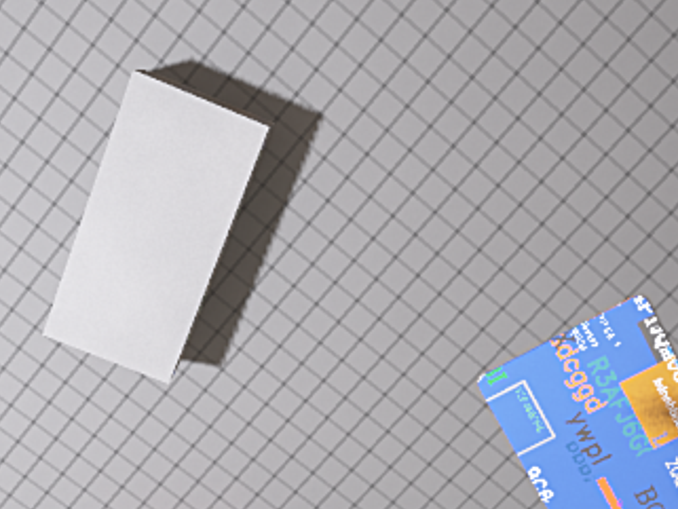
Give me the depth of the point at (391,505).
25.6 cm.
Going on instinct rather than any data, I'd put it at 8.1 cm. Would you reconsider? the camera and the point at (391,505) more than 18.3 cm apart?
Yes.
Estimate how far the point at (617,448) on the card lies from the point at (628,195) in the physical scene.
7.7 cm.
